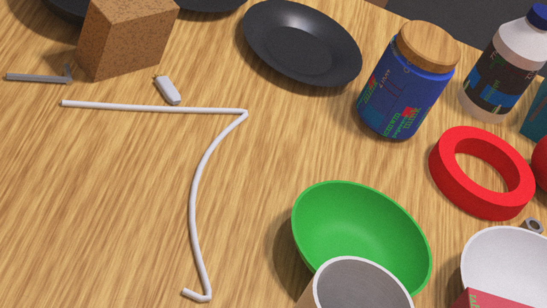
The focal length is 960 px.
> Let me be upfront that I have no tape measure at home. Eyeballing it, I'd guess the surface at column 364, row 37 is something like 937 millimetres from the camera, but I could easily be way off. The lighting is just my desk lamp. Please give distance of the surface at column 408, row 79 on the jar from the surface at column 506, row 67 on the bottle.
153 millimetres
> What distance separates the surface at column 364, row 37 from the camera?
1114 millimetres
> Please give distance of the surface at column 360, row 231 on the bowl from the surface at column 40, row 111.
307 millimetres
